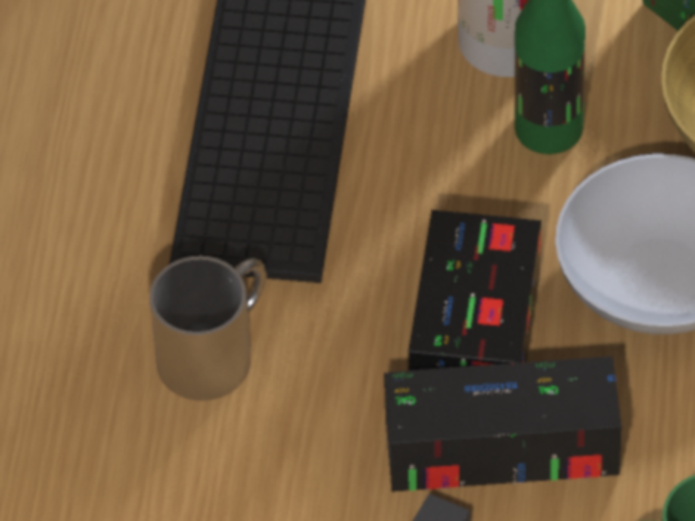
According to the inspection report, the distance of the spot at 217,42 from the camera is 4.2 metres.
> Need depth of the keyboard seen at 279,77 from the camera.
Approx. 4.17 metres
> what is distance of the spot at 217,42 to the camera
4.2 metres
